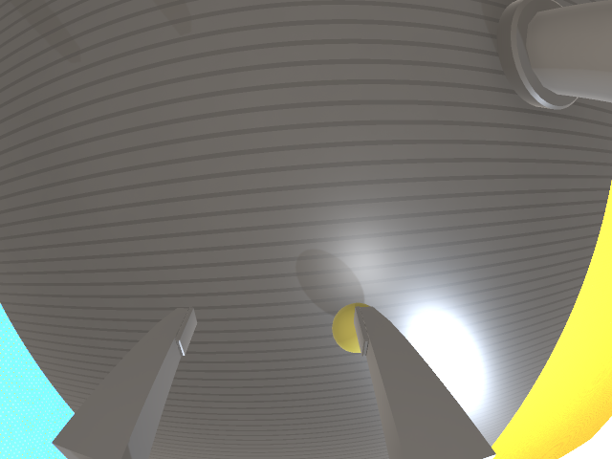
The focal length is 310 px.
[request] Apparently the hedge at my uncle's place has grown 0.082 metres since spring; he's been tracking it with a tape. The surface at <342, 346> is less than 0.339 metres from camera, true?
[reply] yes
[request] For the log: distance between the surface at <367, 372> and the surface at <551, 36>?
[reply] Between the surface at <367, 372> and the surface at <551, 36>, the distance is 0.322 metres.
